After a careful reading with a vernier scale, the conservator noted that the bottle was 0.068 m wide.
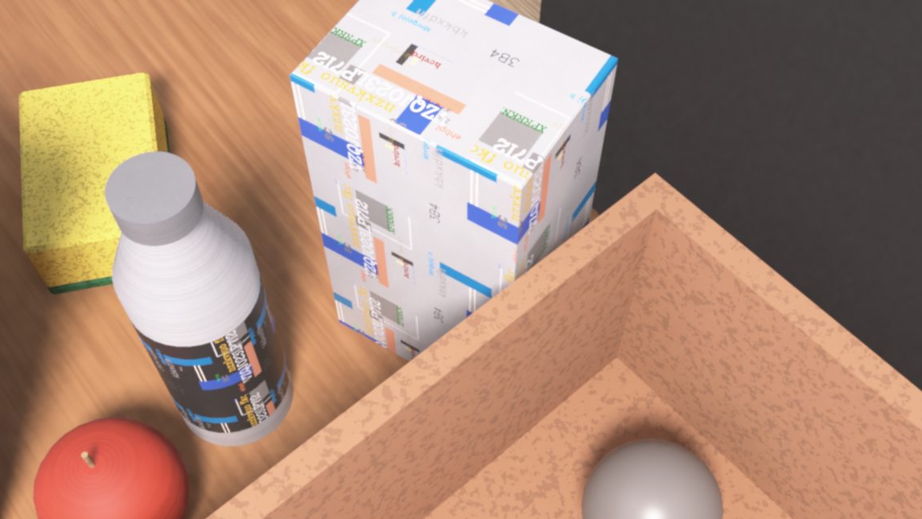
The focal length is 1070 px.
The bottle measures 0.068 m across.
